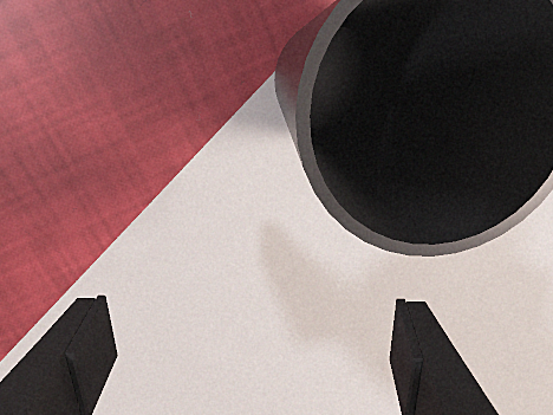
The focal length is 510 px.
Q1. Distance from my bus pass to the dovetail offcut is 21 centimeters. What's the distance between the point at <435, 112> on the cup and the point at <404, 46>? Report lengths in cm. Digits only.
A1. 2.8

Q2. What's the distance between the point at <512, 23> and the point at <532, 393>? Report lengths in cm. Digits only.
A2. 22.1

